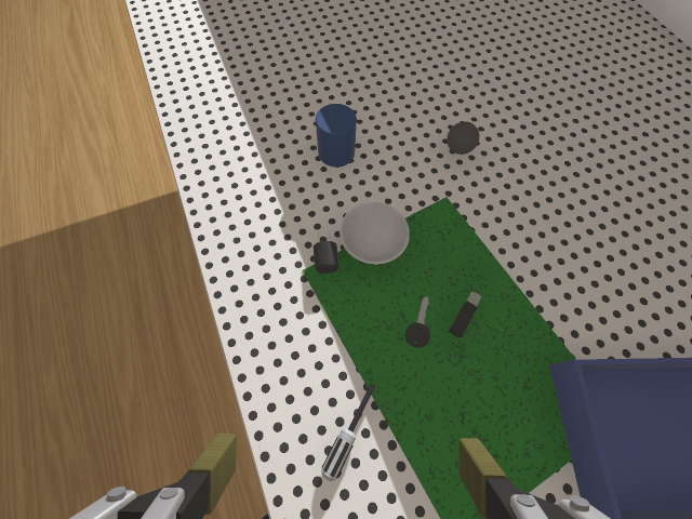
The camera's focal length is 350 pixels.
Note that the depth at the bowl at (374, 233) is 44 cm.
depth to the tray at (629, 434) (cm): 36
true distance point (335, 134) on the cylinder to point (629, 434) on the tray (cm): 45
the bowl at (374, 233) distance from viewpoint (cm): 44
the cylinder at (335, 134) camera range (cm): 43
